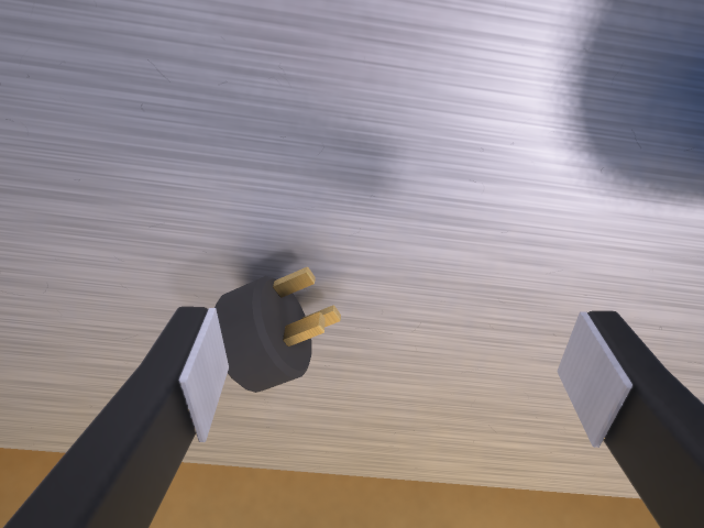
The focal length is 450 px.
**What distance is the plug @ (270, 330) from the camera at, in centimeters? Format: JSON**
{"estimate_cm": 16.4}

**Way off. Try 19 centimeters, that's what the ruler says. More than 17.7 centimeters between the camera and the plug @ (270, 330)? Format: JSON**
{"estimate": true}

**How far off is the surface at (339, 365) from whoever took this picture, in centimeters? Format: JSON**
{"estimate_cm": 25.9}

